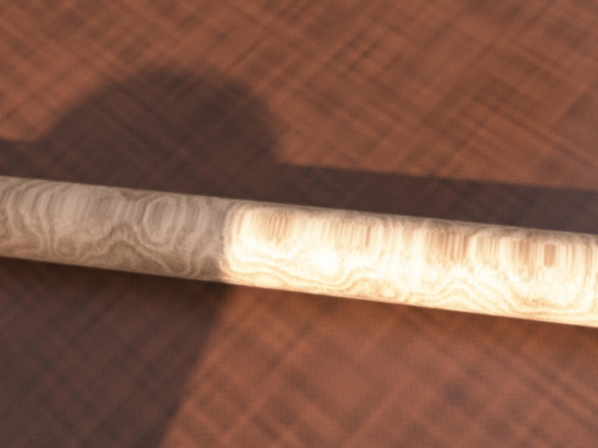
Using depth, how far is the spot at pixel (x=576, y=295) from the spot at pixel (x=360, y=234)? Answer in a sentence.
A straight line from the spot at pixel (x=576, y=295) to the spot at pixel (x=360, y=234) would be 0.059 m long.

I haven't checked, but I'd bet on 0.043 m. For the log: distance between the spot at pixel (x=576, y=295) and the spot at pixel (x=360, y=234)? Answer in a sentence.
The straight-line distance between the spot at pixel (x=576, y=295) and the spot at pixel (x=360, y=234) is 0.059 m.

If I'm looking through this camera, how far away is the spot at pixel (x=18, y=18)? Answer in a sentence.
Measured from the camera, the spot at pixel (x=18, y=18) is 0.328 m away.

